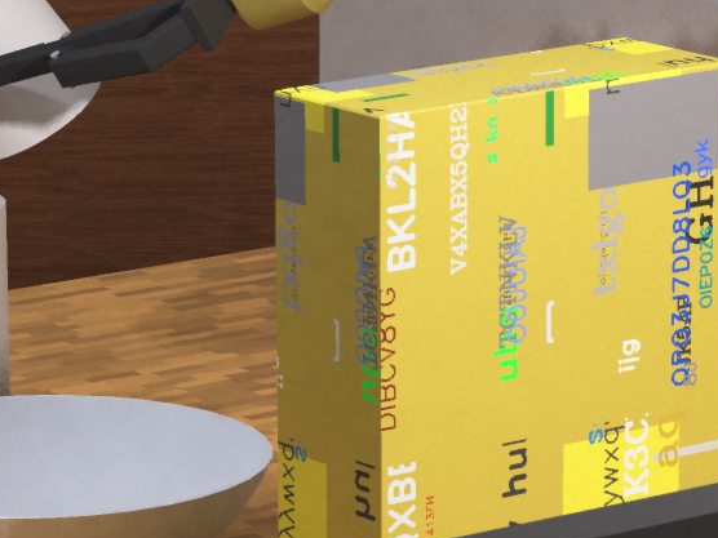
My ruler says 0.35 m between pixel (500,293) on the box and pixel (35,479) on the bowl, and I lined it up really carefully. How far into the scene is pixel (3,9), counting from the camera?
2.26 m
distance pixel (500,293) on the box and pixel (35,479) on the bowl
0.35 m
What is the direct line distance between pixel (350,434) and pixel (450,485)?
0.04 m
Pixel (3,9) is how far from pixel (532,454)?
0.51 m
